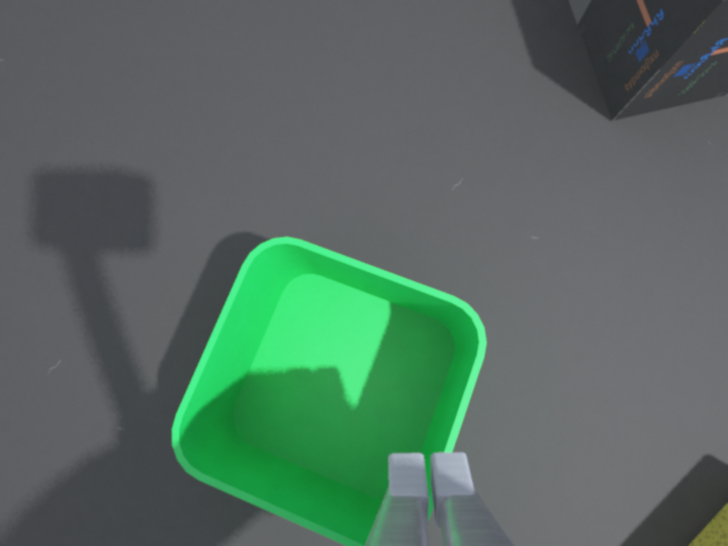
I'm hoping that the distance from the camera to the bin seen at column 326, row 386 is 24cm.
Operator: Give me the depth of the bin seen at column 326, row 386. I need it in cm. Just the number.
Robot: 21.3
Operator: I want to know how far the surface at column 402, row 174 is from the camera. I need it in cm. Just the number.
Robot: 23.4
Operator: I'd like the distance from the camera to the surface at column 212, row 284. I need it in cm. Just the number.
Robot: 22.8
